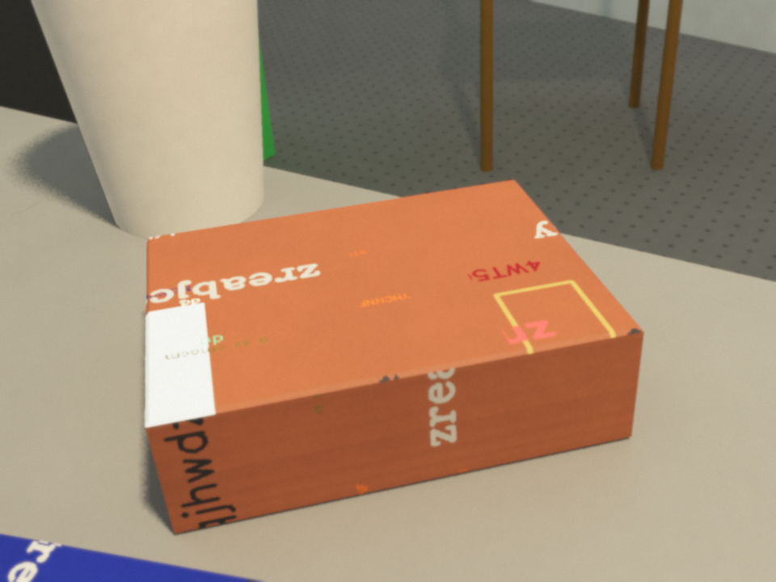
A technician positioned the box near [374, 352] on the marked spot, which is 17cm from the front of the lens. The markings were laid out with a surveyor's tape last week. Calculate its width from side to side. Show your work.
Depth = 17.0 cm (as stated)
Endpoints: (145, 389), (608, 290)
Apparent size = sqrt((608 - 145)^2 + (389 - 290)^2) = 473 px
Focal length: about 870 px
Real size = depth * apparent size / focal length = 17.0 * 473 / 870 = 9.2 cm
